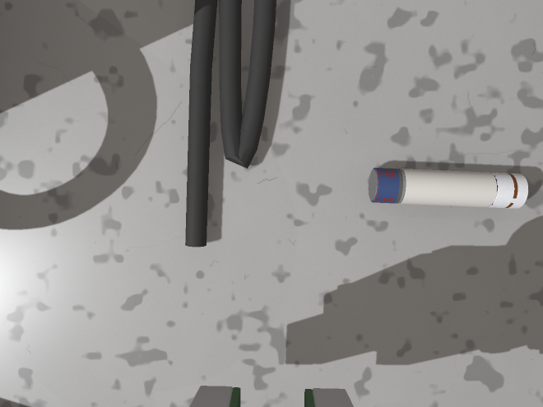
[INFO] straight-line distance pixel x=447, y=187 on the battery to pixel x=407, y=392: 0.068 metres
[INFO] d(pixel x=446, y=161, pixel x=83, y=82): 0.114 metres
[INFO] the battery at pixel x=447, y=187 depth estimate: 0.115 metres
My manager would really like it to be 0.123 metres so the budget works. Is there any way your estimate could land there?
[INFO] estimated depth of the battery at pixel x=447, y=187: 0.115 metres
